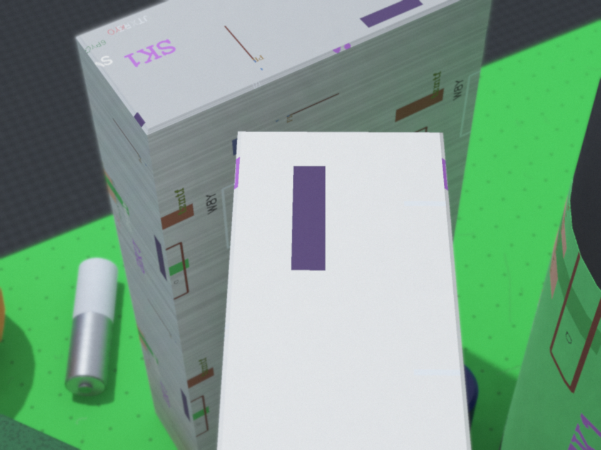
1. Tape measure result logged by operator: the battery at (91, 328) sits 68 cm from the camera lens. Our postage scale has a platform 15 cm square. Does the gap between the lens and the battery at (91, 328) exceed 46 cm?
Yes
